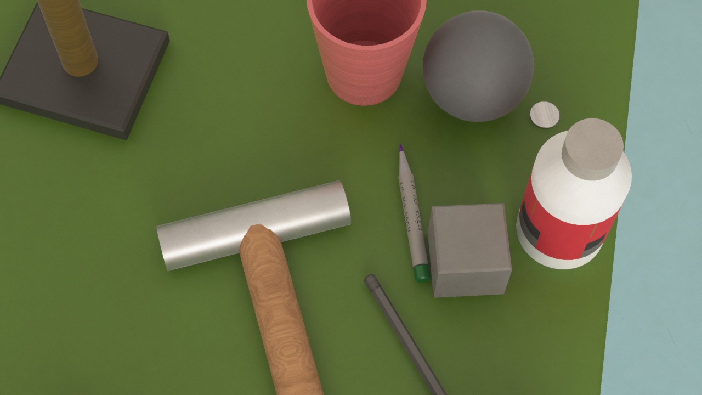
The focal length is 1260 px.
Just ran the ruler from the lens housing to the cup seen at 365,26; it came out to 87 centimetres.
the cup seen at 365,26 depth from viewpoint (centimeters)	87
